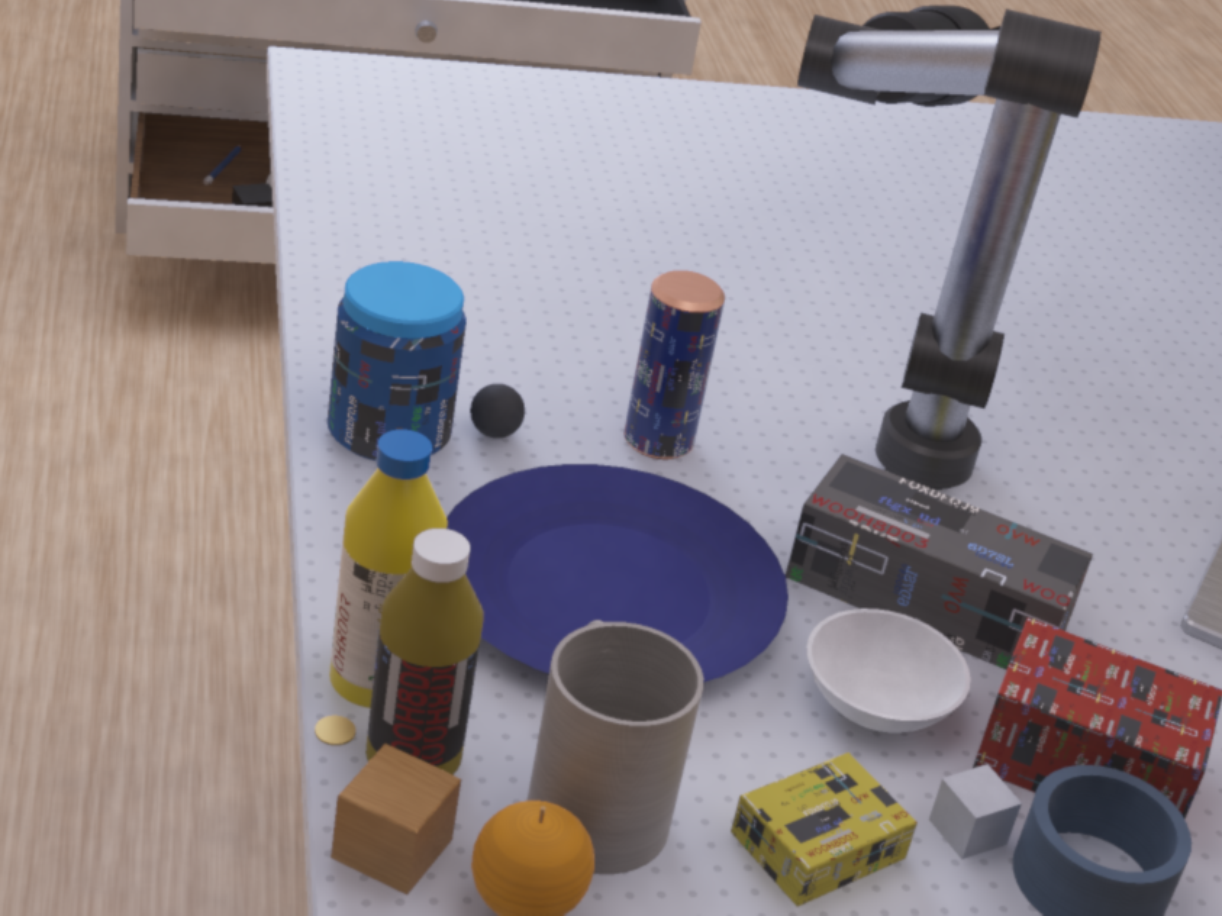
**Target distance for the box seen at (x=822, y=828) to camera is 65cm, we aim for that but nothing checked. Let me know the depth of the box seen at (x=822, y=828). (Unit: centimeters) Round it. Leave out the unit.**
113

